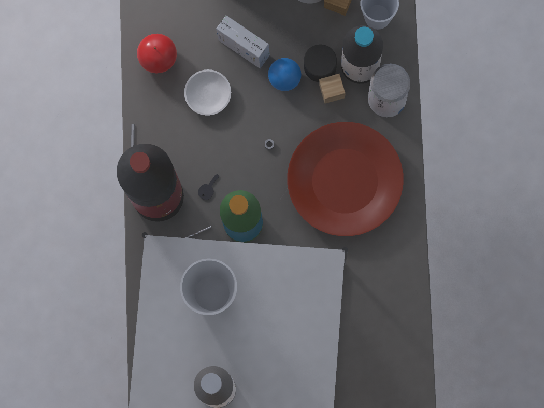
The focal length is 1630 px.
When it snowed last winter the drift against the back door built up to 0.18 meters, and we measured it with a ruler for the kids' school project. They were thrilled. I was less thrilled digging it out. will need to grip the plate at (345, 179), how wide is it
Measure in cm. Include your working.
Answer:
Distance from the camera ≈ 277.5 cm
Edges: (287, 179), (403, 179)
Size in the image = 403 - 287 = 116 px
Actual size = distance from the camera * size in the image / focal length = 277.5 * 116 / 1630 = 19.7 cm
